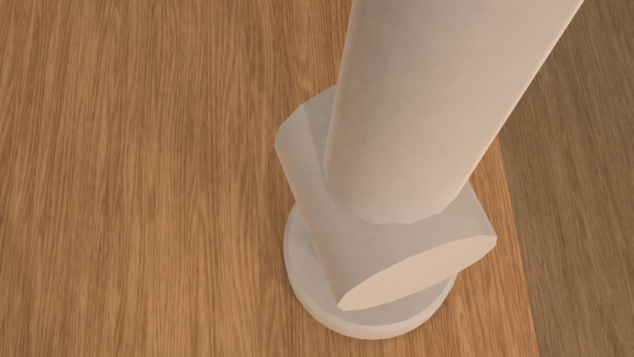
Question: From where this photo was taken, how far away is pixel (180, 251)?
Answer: Roughly 53.1 centimeters

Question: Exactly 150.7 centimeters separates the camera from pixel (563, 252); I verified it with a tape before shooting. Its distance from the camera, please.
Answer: 150.7 centimeters

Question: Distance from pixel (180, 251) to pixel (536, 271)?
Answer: Roughly 113.5 centimeters

